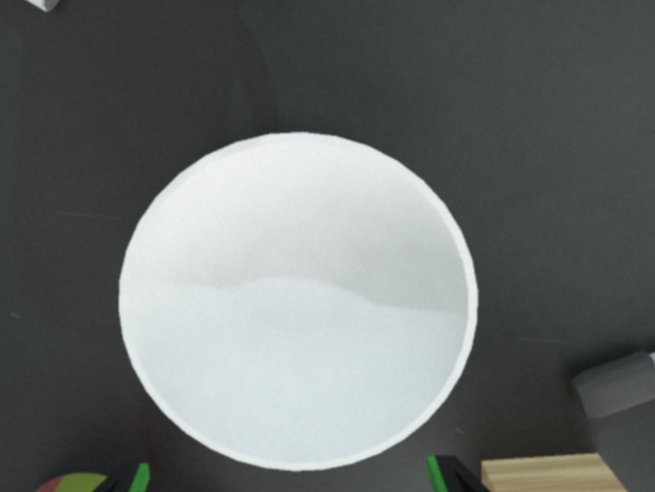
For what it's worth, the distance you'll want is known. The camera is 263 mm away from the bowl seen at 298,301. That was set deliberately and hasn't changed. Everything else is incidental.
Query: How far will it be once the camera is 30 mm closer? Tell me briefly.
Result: That would be 233 mm.
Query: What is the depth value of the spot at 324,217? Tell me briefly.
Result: The depth is 254 mm.
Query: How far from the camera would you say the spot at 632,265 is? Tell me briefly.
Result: 266 mm from the camera.
